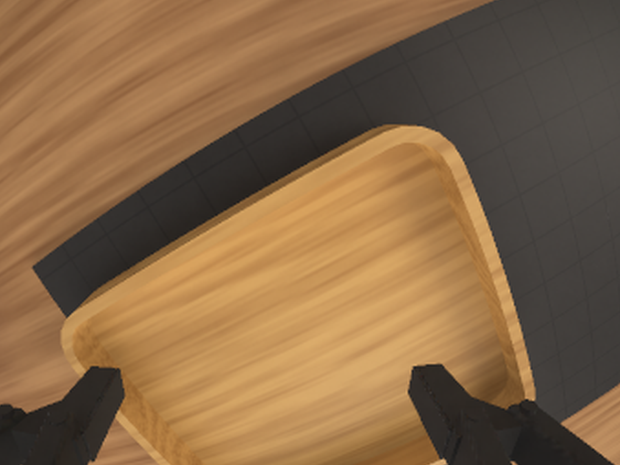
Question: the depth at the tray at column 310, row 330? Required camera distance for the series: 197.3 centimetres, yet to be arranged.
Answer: About 15.8 centimetres

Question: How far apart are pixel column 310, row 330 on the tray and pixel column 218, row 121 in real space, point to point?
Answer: About 8.7 centimetres

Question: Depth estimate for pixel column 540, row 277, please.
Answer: About 16 centimetres

